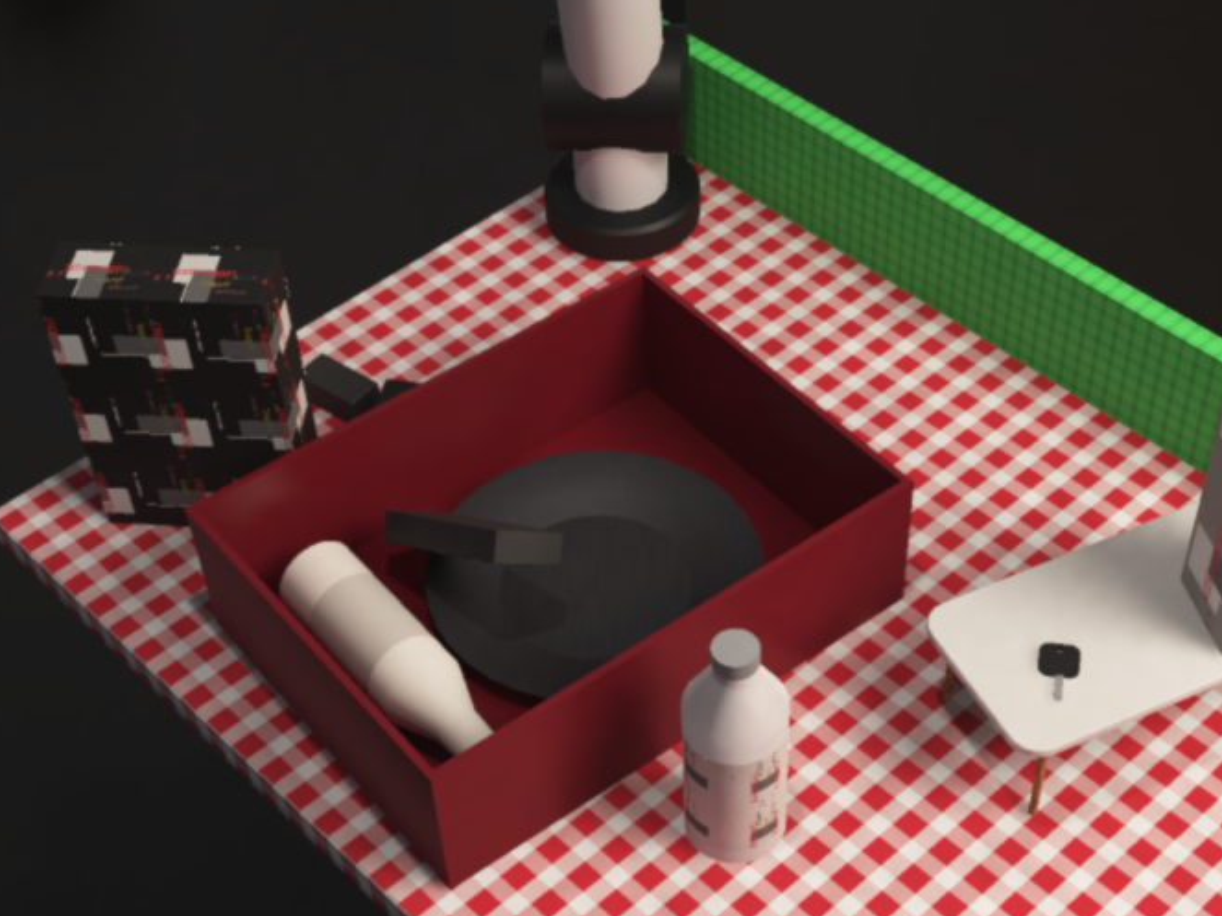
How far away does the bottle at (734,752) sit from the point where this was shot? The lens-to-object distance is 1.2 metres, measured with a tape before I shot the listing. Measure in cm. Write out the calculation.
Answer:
Depth ≈ 120.0 cm, as given
No estimate is needed, so the answer is 120.0 cm.
